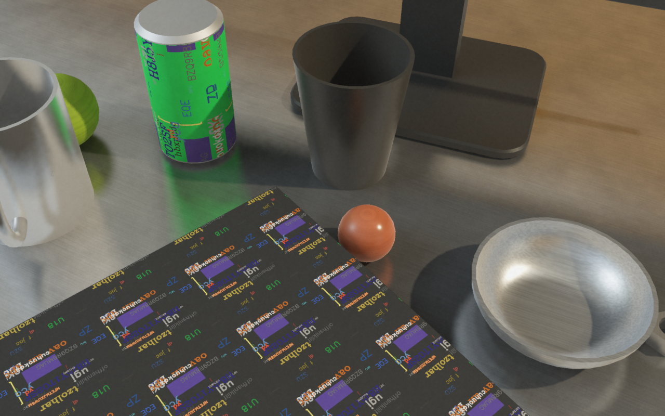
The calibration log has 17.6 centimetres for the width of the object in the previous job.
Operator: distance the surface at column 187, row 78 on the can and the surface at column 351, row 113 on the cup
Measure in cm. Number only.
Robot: 12.8
